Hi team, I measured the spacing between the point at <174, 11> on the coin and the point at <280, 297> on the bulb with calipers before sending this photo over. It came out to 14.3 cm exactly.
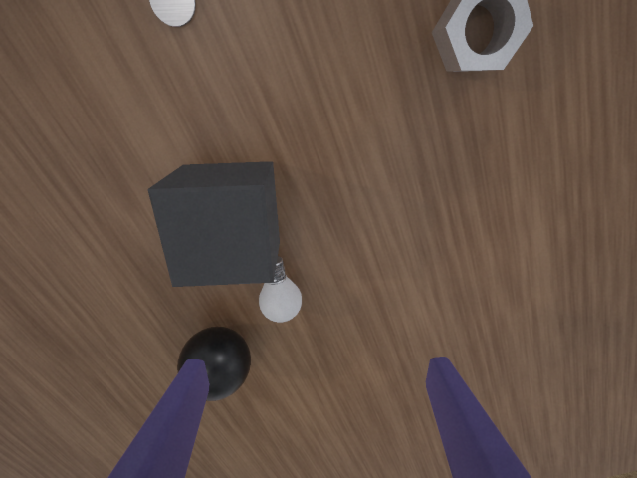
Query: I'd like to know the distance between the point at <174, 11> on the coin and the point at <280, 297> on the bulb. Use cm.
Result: 14.3 cm
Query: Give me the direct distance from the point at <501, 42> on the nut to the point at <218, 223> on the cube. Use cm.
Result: 14.5 cm
